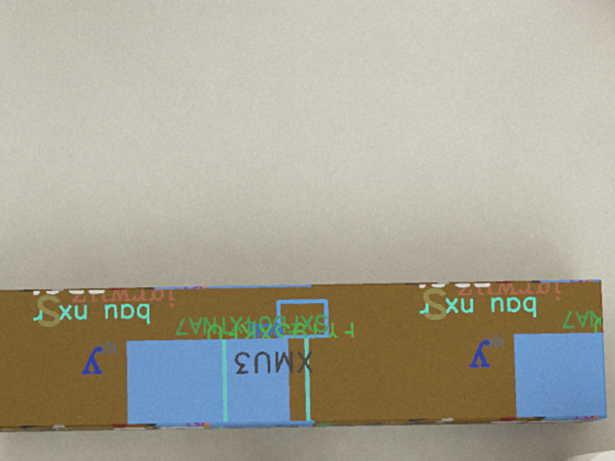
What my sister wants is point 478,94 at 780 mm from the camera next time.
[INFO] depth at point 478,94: 803 mm
